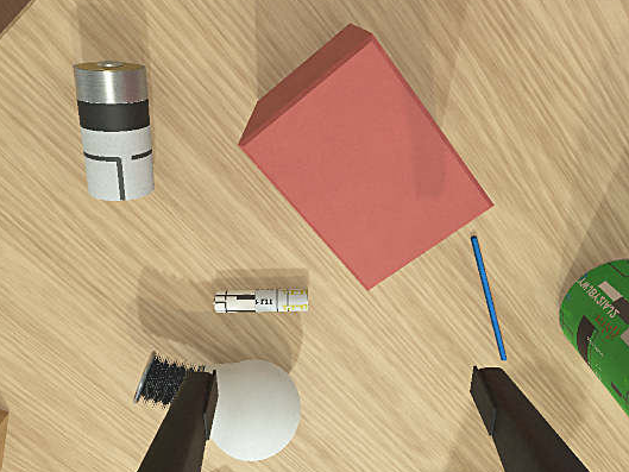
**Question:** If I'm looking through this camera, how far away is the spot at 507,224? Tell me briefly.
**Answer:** The camera sees the spot at 507,224 at a depth of 23.3 centimeters.

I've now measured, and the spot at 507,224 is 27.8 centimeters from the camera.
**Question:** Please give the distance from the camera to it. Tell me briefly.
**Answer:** In camera coordinates, the spot at 507,224 has a depth of 27.8 centimeters.

